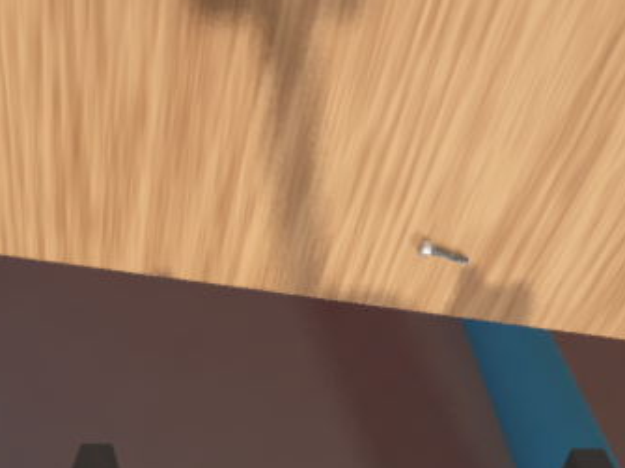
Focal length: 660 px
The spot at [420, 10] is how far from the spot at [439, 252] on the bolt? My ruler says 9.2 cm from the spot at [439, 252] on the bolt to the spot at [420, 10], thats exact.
Using the given value, 9.2 cm.
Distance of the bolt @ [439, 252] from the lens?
The camera is 26.4 cm from the bolt @ [439, 252].
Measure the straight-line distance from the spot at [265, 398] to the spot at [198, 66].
57.5 cm
